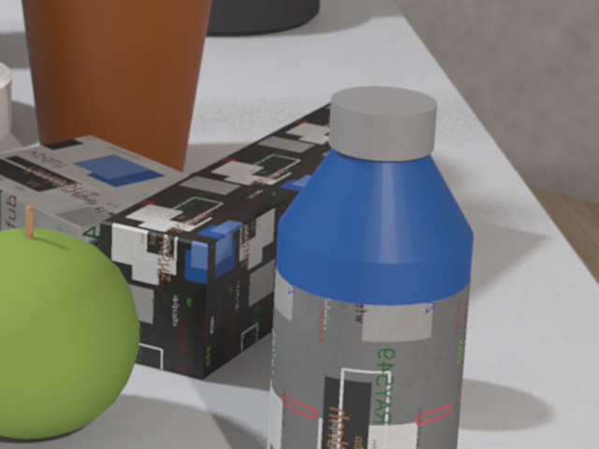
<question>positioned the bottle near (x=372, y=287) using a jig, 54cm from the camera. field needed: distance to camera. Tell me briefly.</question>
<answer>The bottle near (x=372, y=287) has a depth from the camera of 54cm.</answer>
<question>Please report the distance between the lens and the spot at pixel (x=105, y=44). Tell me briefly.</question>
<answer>The spot at pixel (x=105, y=44) has a depth from the camera of 80.8cm.</answer>
